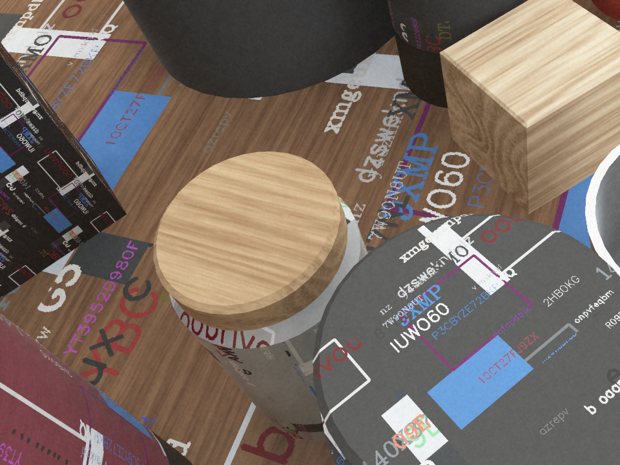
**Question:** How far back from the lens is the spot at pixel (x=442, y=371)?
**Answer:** The range from the camera to the spot at pixel (x=442, y=371) is 14 cm.

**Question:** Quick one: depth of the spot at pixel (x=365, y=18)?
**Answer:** Seen from the camera, the spot at pixel (x=365, y=18) lies at a depth of 41 cm.

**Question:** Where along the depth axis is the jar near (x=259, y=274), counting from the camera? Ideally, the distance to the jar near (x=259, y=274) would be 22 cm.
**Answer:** The scene depth at the jar near (x=259, y=274) is 21 cm.

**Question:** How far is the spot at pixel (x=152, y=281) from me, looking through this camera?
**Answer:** In camera coordinates, the spot at pixel (x=152, y=281) has a depth of 37 cm.

